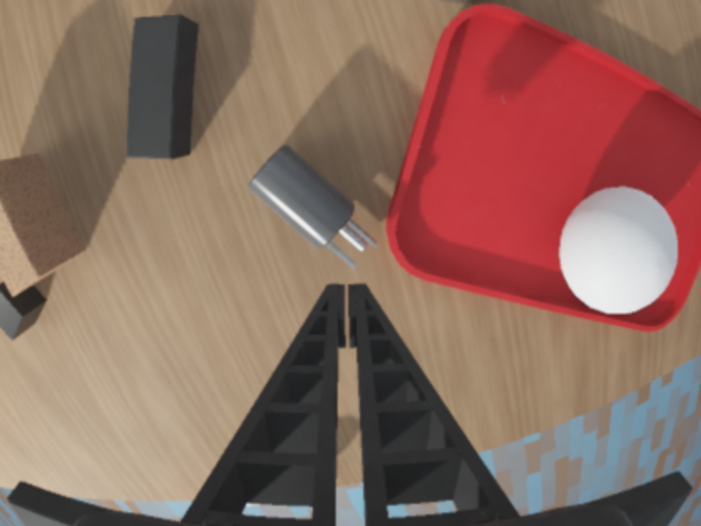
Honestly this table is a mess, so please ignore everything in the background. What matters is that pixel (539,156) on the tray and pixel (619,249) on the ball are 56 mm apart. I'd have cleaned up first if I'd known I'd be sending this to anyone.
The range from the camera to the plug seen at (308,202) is 148 mm.
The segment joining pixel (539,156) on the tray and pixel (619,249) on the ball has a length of 56 mm.
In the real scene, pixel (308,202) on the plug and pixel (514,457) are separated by 1357 mm, point to point.
